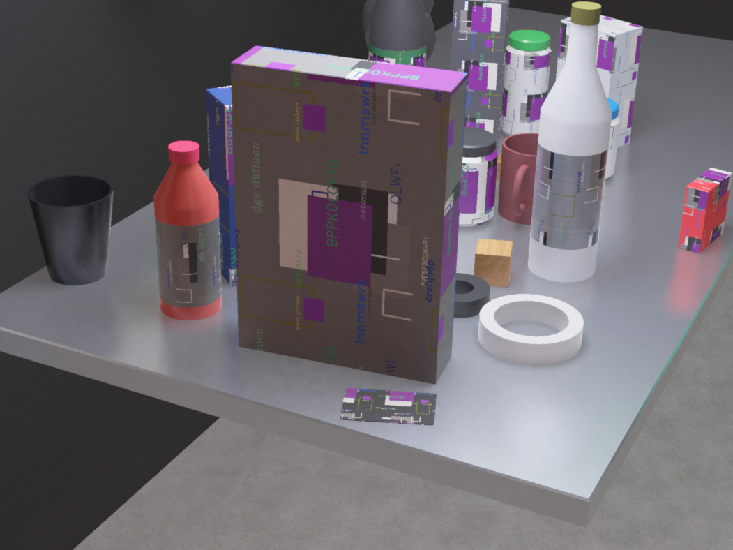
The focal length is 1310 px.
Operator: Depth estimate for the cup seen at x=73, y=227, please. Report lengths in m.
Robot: 1.372 metres
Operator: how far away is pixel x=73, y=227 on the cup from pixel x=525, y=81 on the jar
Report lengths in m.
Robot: 0.71 metres
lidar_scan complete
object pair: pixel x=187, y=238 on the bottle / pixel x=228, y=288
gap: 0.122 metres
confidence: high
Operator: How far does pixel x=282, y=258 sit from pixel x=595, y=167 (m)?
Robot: 0.369 metres
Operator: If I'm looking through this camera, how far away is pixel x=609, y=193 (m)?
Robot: 1.671 metres
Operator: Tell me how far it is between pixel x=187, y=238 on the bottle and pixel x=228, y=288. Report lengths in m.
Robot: 0.122 metres
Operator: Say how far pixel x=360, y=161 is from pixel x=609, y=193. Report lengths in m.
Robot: 0.593 metres
